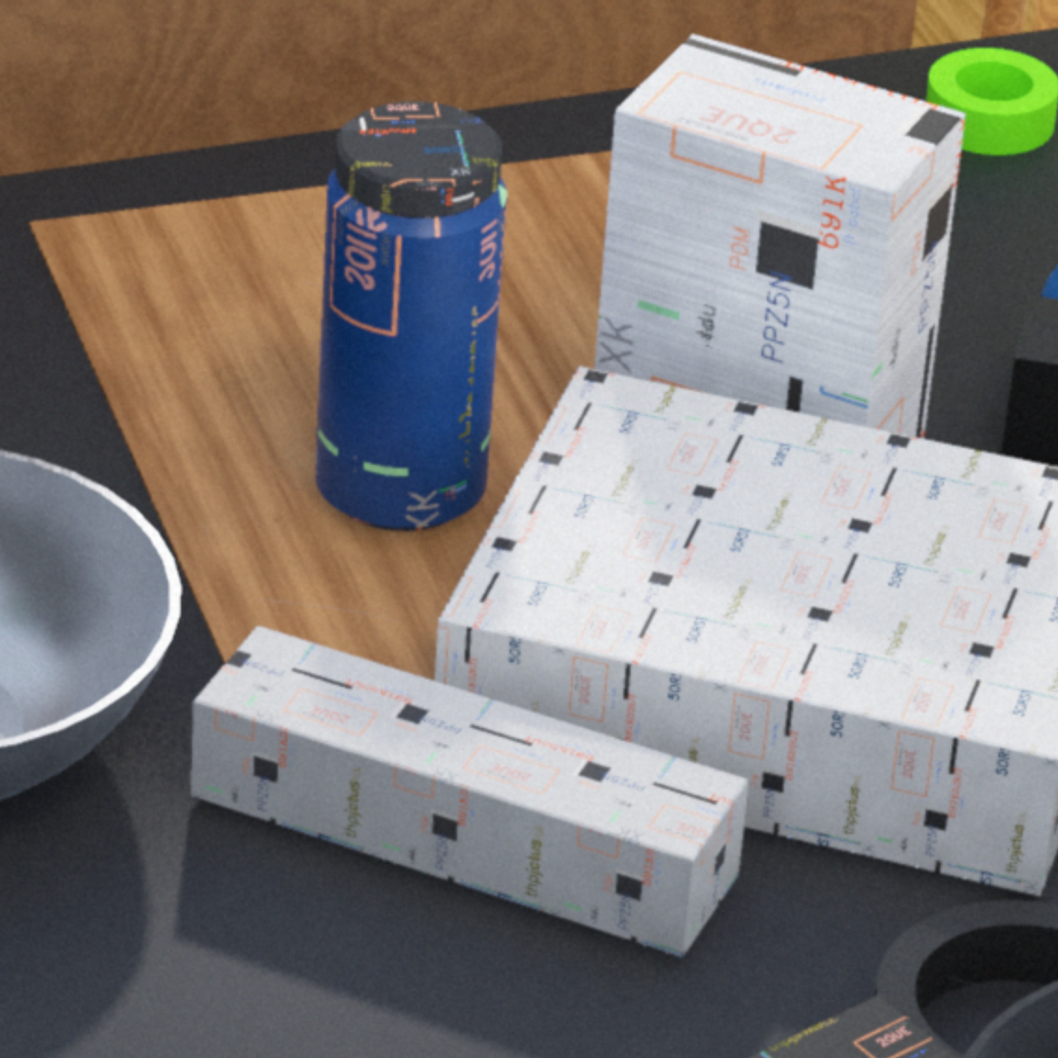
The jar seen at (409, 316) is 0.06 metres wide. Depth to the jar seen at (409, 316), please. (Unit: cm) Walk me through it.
True size = 6.0 cm, as given
Edge pixels: (321, 312), (496, 320)
Size in the image = sqrt((496 - 321)^2 + (320 - 312)^2) = 175 px
Focal length ≈ 5220 px
Distance from the camera = focal length * true size / size in the image = 5220 * 6.0 / 175 = 179.0 cm
